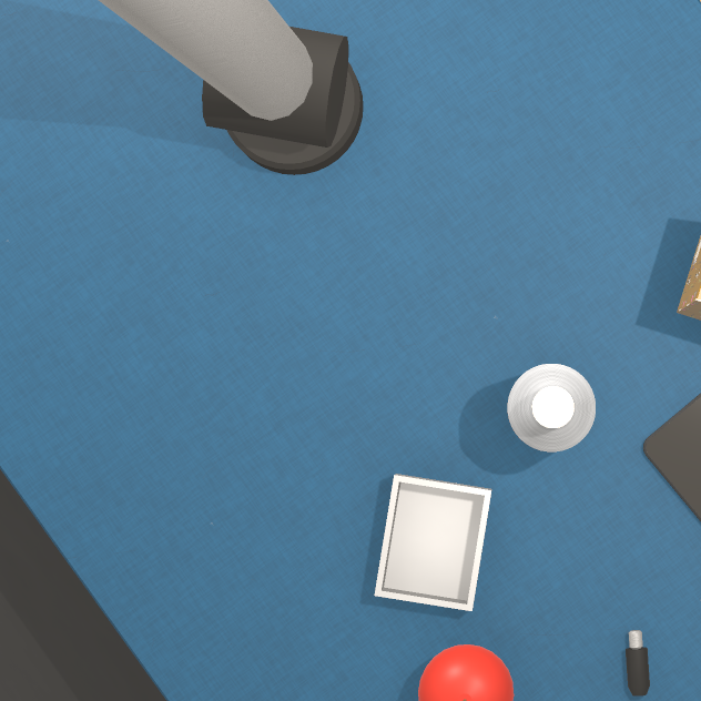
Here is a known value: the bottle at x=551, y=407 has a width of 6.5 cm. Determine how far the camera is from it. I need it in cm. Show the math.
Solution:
True span ≈ 6.5 cm (given)
Edges: (508, 407), (595, 407)
Span in pixels = 595 - 508 = 87 px
Focal length ≈ 1620 px
Distance from the camera = focal length * true span / span in pixels = 1620 * 6.5 / 87 = 121.0 cm
